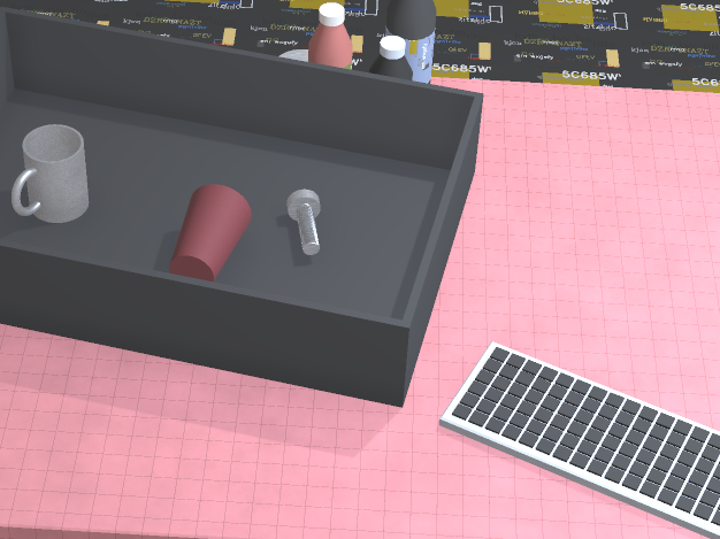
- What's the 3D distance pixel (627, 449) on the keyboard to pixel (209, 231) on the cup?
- about 0.51 m
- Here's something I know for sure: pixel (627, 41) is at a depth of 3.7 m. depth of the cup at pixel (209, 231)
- about 1.96 m
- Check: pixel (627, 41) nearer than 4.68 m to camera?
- yes
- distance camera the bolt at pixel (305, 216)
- about 2.04 m
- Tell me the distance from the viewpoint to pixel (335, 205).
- about 2.1 m
